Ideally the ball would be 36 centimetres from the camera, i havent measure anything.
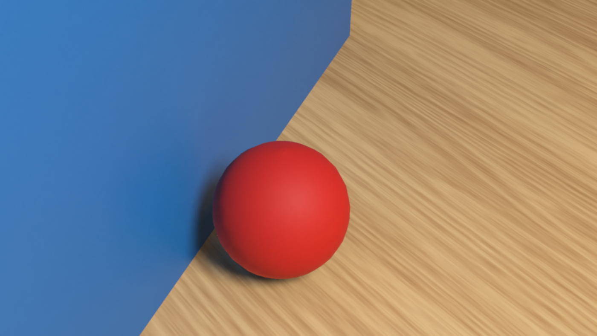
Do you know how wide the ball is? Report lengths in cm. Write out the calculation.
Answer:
Depth ≈ 35.5 cm
Endpoints: (212, 209), (349, 209)
Size in pixels = 349 − 212 = 137 px
Focal length ≈ 1020 px
Real size = depth × size in pixels ÷ focal length = 35.5 × 137 ÷ 1020 = 4.8 cm
